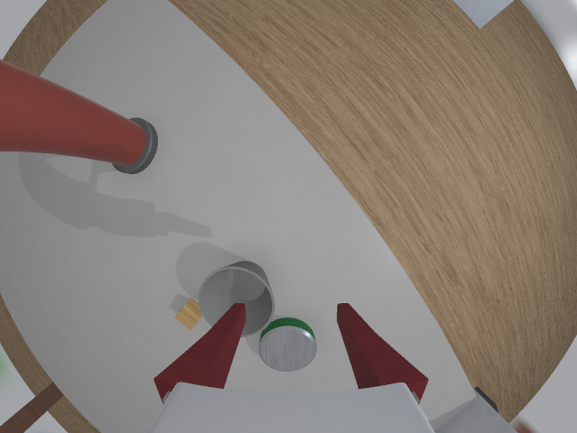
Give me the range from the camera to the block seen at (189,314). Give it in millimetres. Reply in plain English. 303 millimetres.
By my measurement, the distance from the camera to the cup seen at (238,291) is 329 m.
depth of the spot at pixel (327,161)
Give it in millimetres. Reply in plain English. 1171 millimetres or so.
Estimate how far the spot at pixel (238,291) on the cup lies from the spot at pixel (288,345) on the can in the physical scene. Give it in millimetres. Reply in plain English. It comes to 105 millimetres.
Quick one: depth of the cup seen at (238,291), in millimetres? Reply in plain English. About 329 millimetres, going by the photo. Is 329 m a typo?
